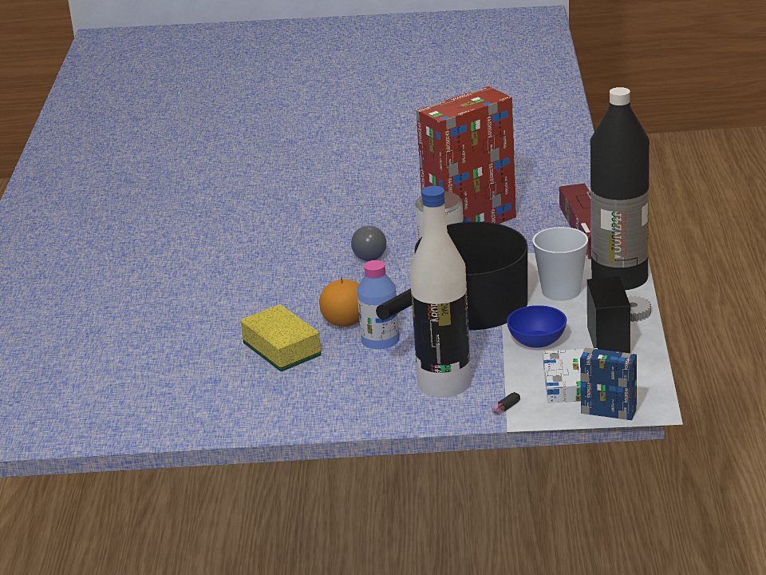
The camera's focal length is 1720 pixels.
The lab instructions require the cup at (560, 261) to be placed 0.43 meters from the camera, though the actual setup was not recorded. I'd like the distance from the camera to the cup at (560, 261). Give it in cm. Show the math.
Actual span ≈ 7.1 cm
Endpoints: (537, 263), (584, 263)
Span in the image = 584 − 537 = 47 px
Distance = focal length × actual span ÷ span in the image = 1720 × 7.1 ÷ 47 = 259.8 cm
